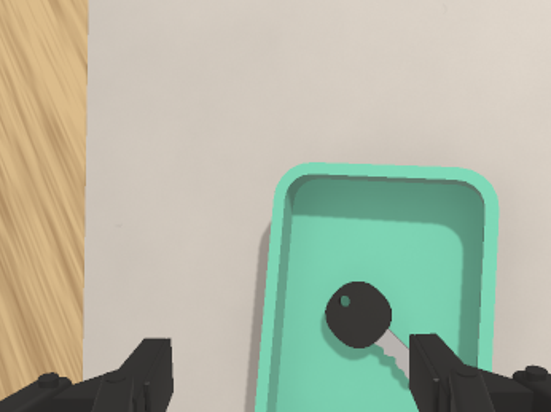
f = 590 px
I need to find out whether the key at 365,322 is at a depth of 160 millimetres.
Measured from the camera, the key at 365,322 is 206 millimetres away.
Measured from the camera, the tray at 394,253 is 209 millimetres away.
